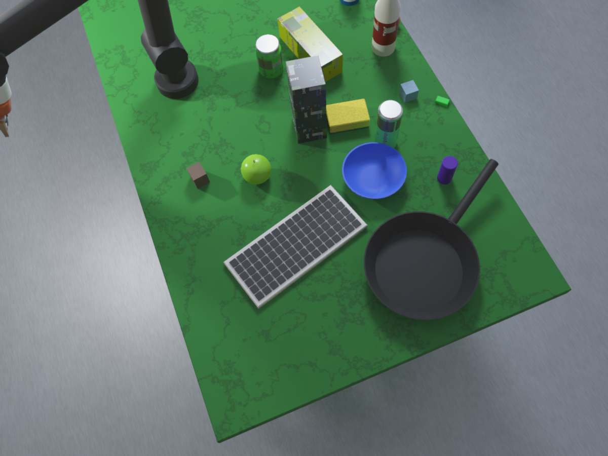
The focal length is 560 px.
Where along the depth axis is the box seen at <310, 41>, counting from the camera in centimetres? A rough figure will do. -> 139 centimetres
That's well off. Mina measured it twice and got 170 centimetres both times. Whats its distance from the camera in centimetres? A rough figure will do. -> 170 centimetres
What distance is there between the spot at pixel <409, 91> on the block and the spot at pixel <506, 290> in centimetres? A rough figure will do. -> 64 centimetres
